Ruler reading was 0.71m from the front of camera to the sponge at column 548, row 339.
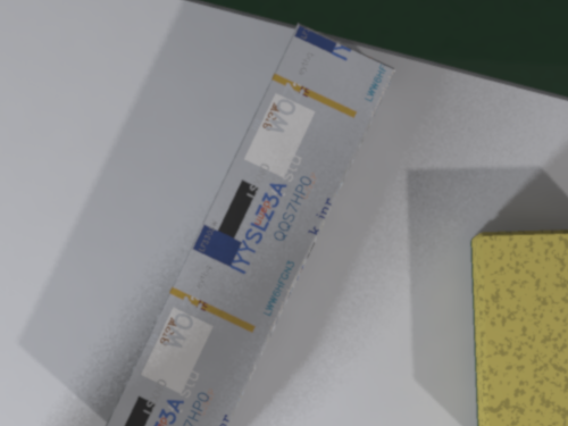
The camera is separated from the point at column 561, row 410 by 0.708m.
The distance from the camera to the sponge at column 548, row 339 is 0.71m.
